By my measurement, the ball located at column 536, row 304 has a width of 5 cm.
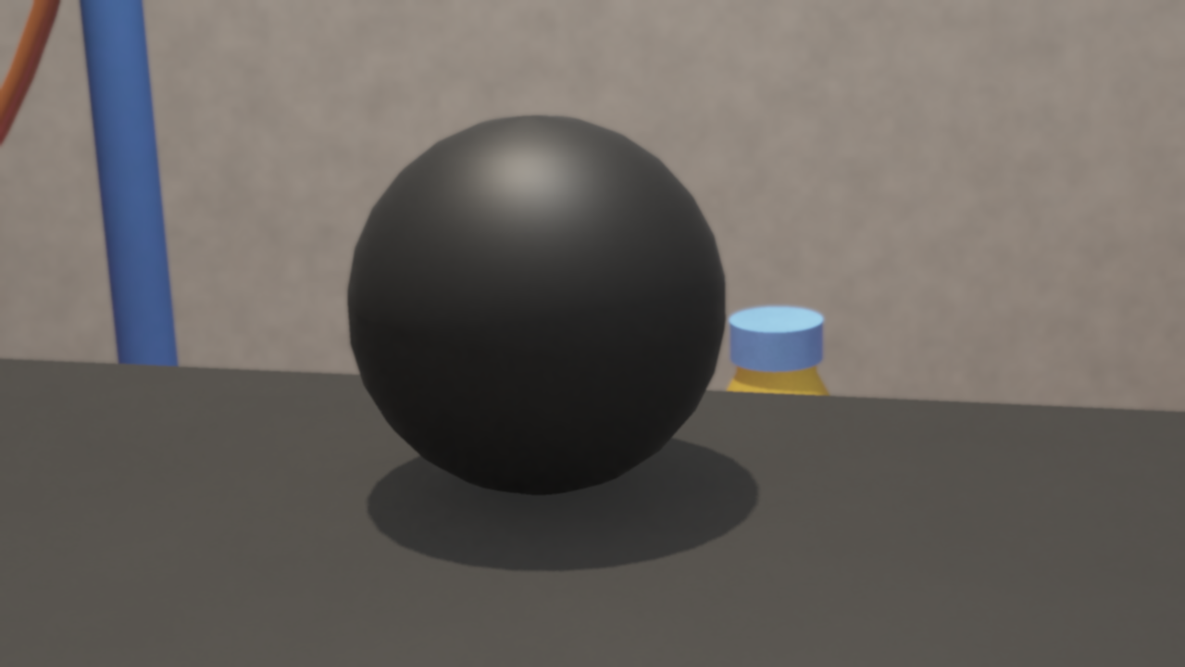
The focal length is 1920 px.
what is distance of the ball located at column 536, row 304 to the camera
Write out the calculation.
Real size ≈ 5.0 cm (given)
Edge pixels: (347, 304), (725, 304)
Size in pixels = 725 − 347 = 378 px
Distance from the camera = focal length × real size ÷ size in pixels = 1920 × 5.0 ÷ 378 = 25.4 cm
